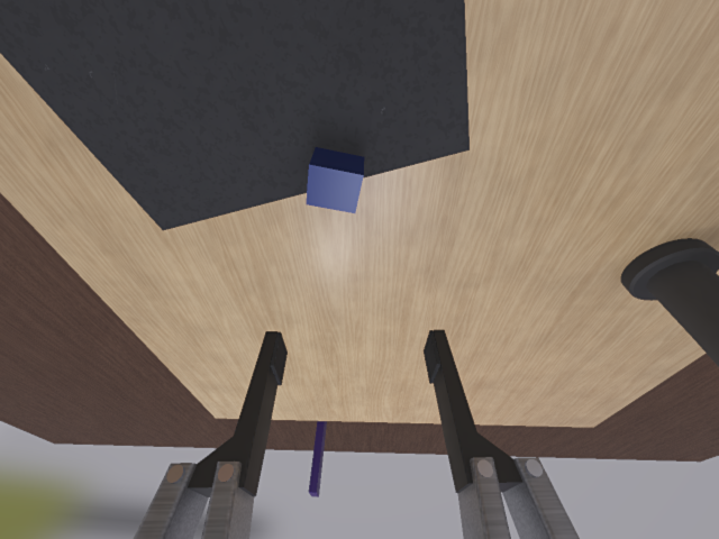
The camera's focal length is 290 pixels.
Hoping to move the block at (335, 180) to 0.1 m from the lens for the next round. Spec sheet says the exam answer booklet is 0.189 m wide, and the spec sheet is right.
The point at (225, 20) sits 0.215 m from the camera.
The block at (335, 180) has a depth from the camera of 0.256 m.
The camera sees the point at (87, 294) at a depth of 1.857 m.
